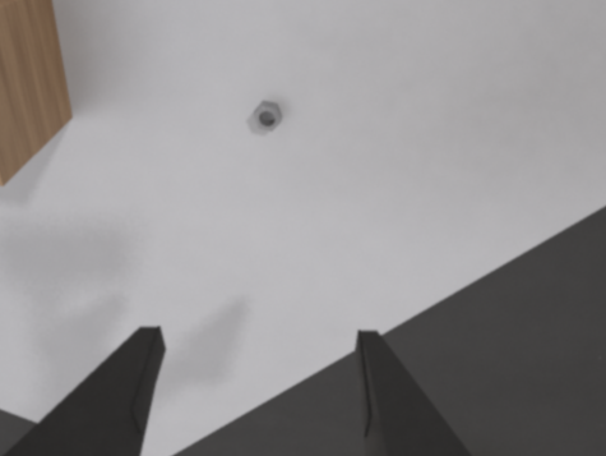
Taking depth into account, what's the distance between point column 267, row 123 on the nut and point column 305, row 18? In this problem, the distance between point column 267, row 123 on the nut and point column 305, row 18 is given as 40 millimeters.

40 millimeters

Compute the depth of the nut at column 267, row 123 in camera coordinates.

172 millimeters

